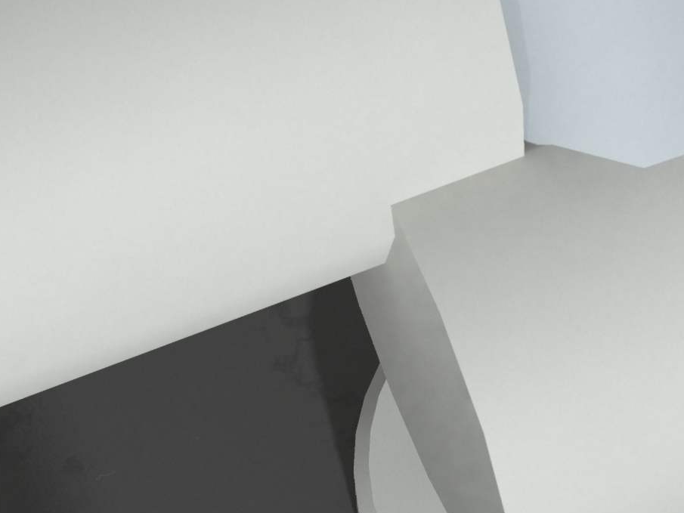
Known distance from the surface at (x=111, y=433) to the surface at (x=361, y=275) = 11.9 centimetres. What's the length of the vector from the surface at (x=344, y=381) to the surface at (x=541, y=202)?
Around 15.6 centimetres
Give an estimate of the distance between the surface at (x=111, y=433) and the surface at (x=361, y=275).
11.9 centimetres
